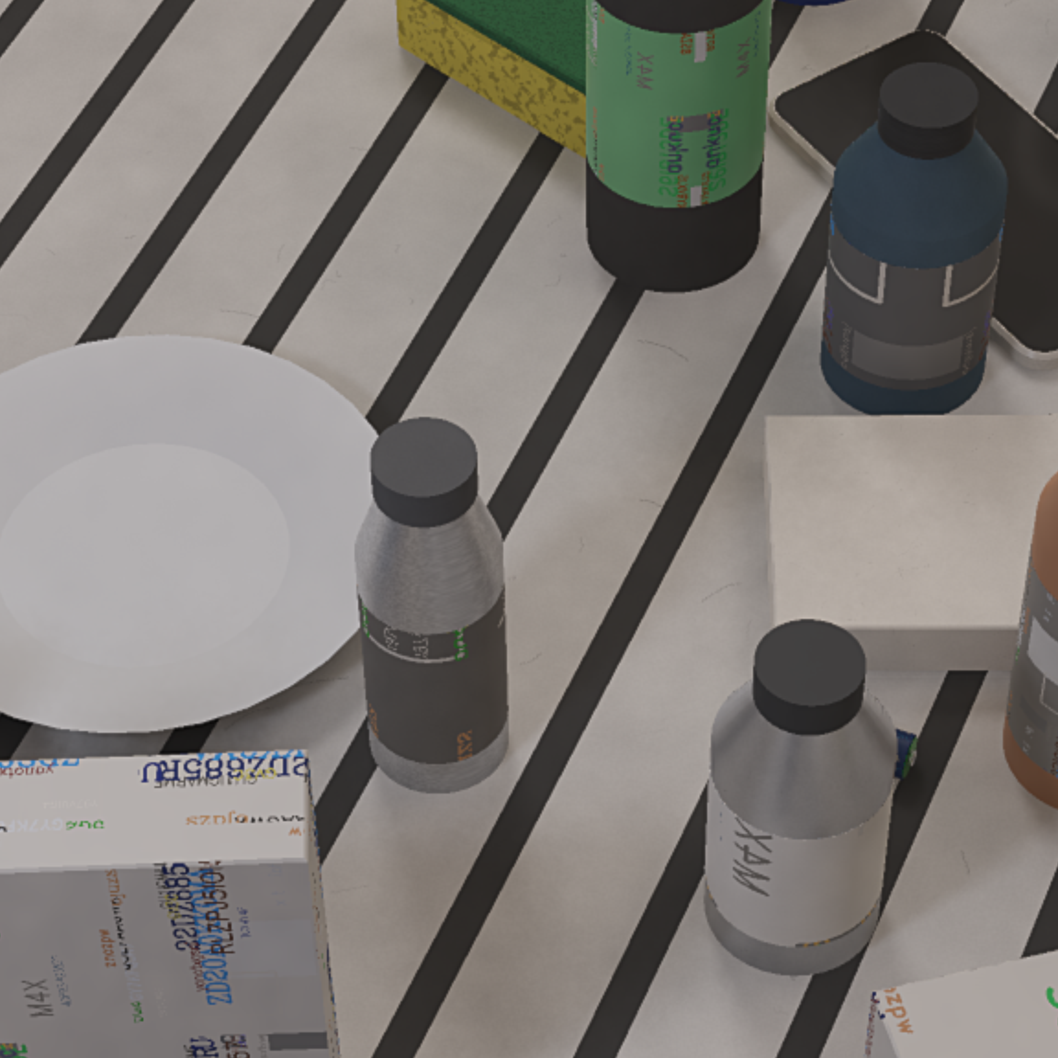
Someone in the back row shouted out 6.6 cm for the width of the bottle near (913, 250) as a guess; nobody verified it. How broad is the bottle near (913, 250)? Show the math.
Depth ≈ 107.7 cm
Edge pixels: (828, 232), (1001, 247)
Size in pixels = √((1001 − 828)² + (247 − 232)²) = 174 px
Focal length ≈ 3410 px
True size = depth × size in pixels / focal length = 107.7 × 174 / 3410 = 5.5 cm
